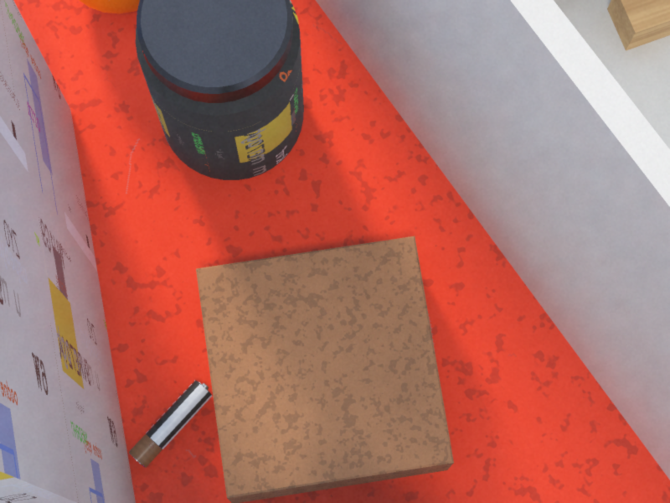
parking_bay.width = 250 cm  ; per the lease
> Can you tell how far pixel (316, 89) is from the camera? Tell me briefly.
70.1 cm from the camera.
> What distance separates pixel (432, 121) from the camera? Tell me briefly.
It's 65.3 cm away.
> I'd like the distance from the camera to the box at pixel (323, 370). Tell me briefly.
The depth is 63.1 cm.
